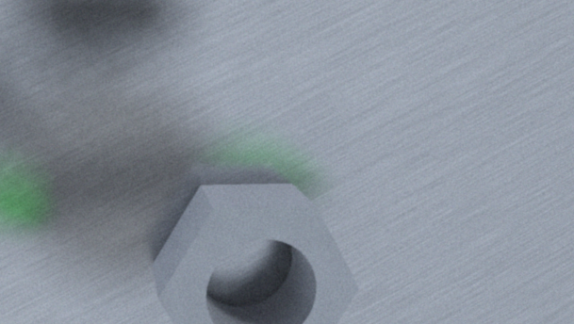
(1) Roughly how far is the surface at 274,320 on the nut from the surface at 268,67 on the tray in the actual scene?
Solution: 4.9 cm
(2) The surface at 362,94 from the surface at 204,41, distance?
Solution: 3.4 cm
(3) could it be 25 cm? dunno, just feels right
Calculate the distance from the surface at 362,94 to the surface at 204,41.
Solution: 3.4 cm
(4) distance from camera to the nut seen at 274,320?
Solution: 13 cm
